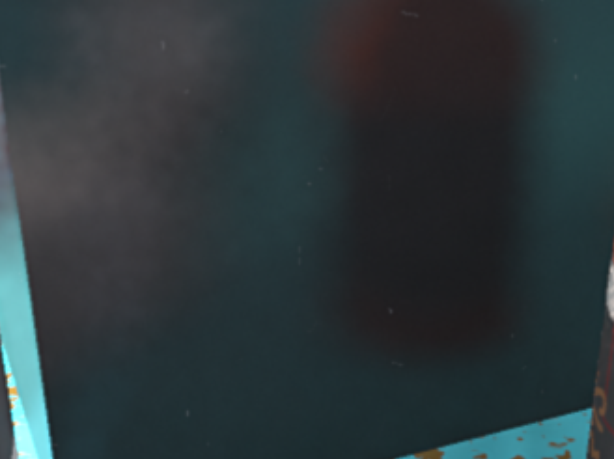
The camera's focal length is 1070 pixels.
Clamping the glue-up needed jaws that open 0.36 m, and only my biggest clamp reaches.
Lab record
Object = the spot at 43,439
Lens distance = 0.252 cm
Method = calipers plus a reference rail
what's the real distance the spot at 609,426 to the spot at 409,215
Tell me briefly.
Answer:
I'd say 0.067 m.
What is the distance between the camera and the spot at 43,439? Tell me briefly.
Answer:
0.252 cm can't be right. It looks like about 0.252 m.
